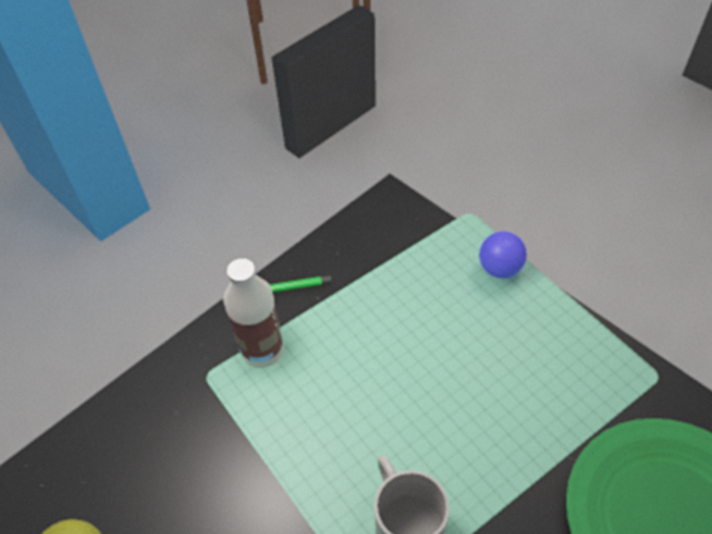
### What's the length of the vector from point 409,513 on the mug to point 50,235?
About 173.9 centimetres.

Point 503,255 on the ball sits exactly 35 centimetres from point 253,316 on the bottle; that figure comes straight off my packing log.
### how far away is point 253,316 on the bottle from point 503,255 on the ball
I get 35 centimetres.

